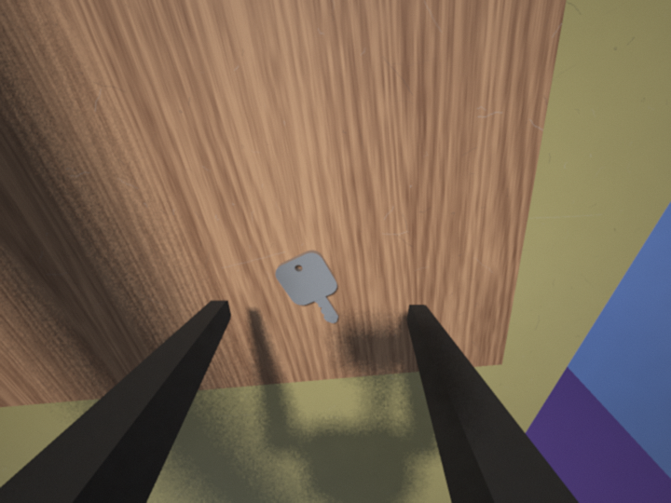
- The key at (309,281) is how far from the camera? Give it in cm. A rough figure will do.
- 14 cm
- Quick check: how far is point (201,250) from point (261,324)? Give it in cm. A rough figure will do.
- 5 cm
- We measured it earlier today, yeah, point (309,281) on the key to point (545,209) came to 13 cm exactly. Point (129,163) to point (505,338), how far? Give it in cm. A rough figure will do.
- 24 cm
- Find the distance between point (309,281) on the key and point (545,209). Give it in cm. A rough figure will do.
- 13 cm
